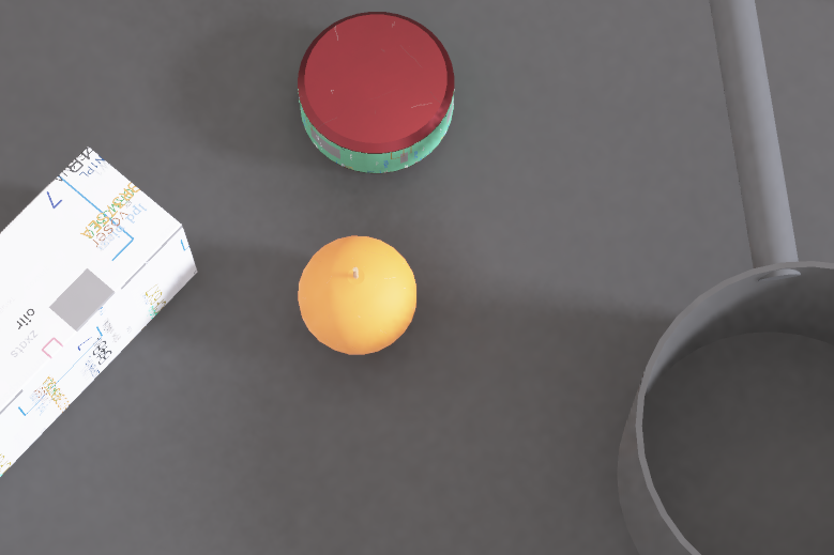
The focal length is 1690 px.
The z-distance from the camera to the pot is 88.4 cm.
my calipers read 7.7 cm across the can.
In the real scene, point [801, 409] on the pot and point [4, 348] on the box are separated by 37.8 cm, point to point.
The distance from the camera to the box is 77.1 cm.
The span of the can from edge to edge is 7.7 cm.
